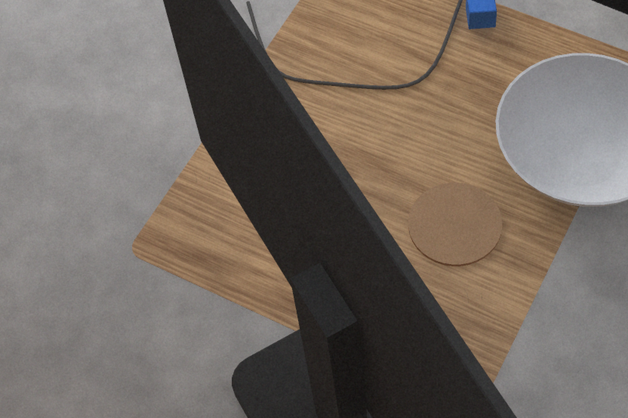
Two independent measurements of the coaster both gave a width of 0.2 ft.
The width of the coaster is 0.2 ft.
